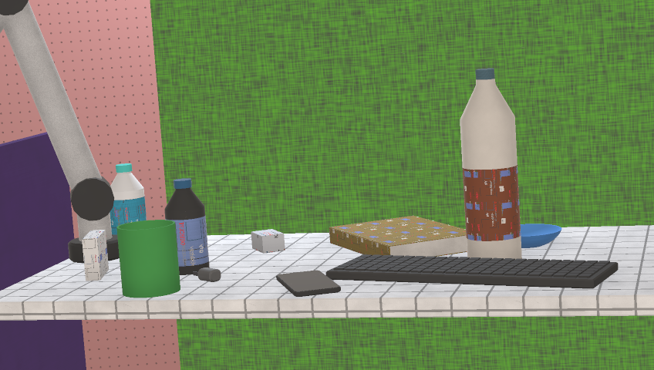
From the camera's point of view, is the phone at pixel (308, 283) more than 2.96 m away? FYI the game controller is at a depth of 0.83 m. No
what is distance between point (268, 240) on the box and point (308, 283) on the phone Approx. 0.34 m
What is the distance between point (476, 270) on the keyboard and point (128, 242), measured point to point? Approx. 0.54 m
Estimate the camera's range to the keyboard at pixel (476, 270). Approx. 2.19 m
